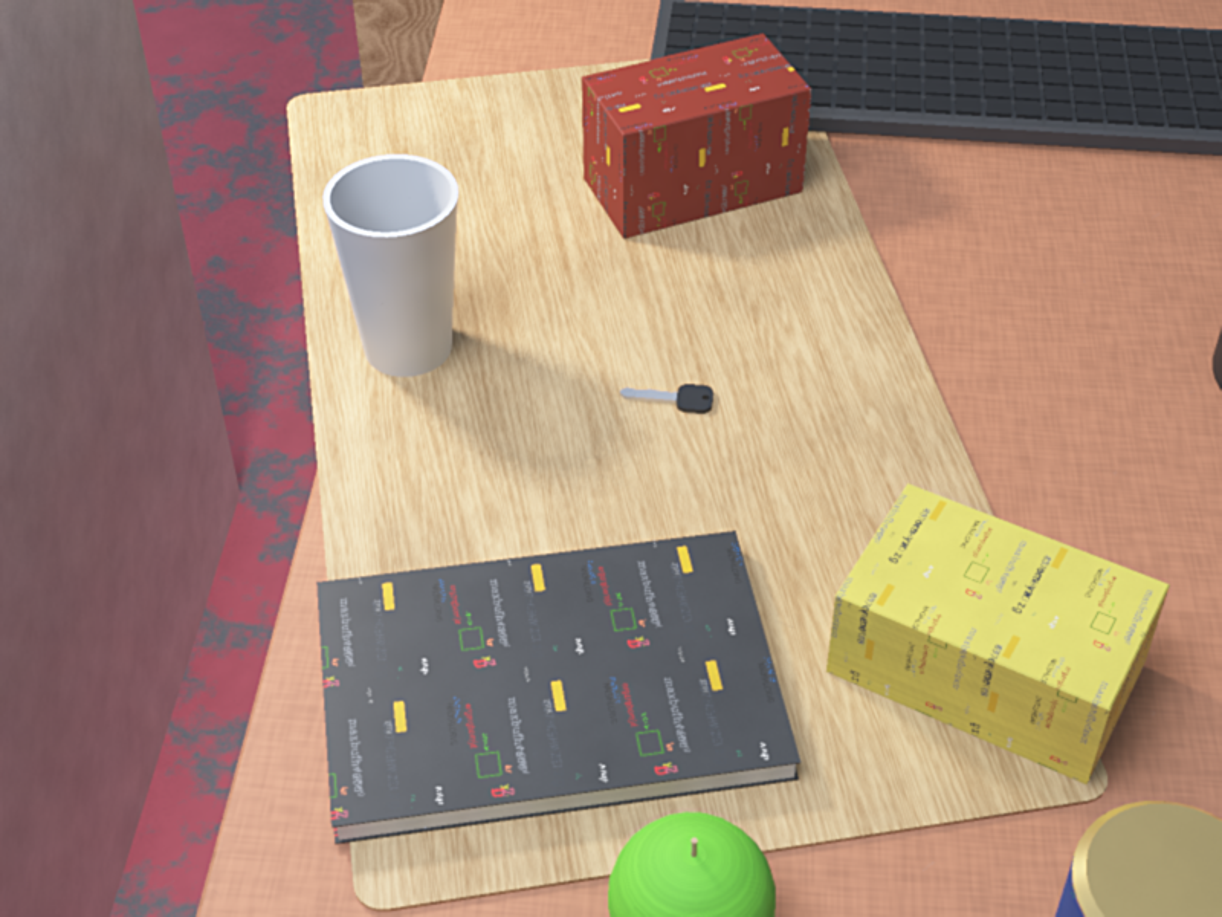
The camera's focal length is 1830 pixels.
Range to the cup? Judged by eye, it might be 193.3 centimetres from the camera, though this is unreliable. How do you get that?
Actual span: about 12.0 cm
Edge pixels: (391, 155), (391, 375)
Apparent span = 375 - 155 = 220 px
Depth = focal length * actual span / apparent span = 1830 * 12.0 / 220 = 99.8 cm
